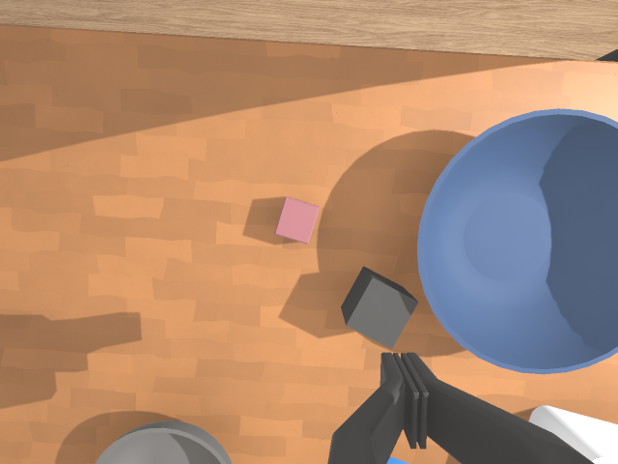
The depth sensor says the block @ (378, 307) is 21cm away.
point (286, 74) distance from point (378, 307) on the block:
16.2cm
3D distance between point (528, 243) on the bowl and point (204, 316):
23.1cm
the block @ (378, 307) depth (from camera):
21cm
